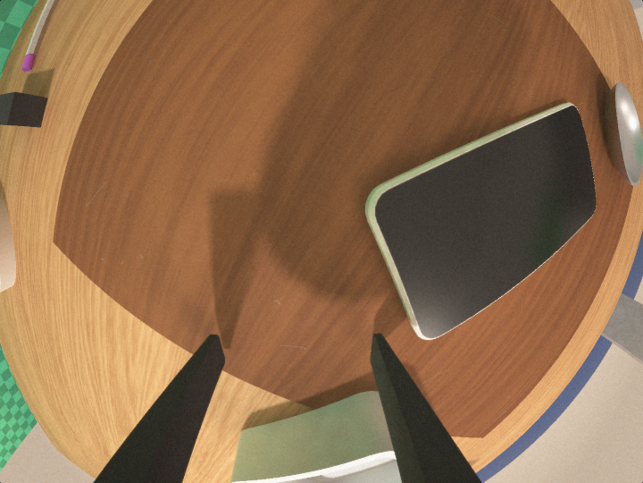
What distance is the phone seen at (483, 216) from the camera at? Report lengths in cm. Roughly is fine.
9 centimetres
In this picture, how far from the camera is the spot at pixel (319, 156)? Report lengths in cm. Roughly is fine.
9 centimetres
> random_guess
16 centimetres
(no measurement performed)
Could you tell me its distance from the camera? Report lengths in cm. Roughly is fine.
9 centimetres
